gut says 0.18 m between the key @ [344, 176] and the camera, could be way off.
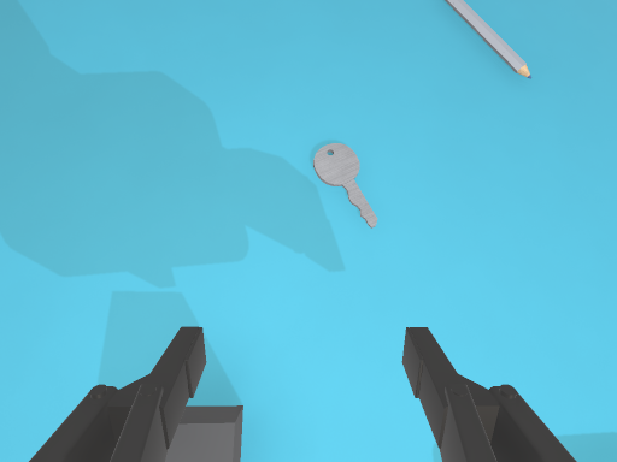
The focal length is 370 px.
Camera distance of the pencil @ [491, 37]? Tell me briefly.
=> The camera sees the pencil @ [491, 37] at a depth of 0.25 m.
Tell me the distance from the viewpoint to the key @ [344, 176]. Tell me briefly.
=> The key @ [344, 176] sits 0.21 m from the camera.
